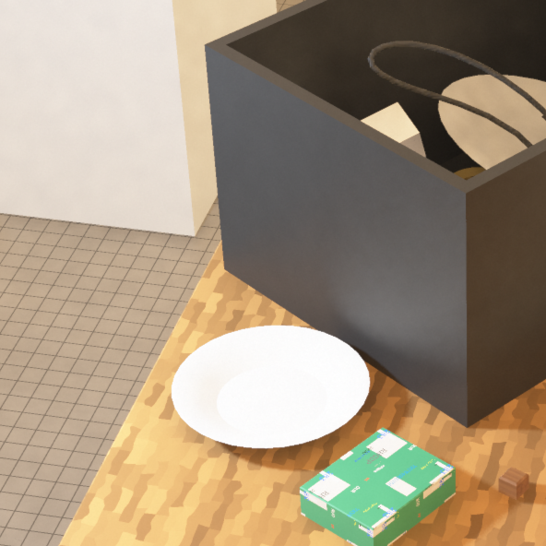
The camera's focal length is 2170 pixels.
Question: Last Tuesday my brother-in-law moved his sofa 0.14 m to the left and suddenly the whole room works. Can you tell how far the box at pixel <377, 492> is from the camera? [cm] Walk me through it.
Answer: Real size ~ 9.6 cm
Edge pixels: (328, 528), (427, 451)
Size in the image = sqrt((427 - 328)**2 + (528 - 451)**2) = 125 px
Distance = focal length * real size / size in the image = 2170 * 9.6 / 125 = 166.7 cm
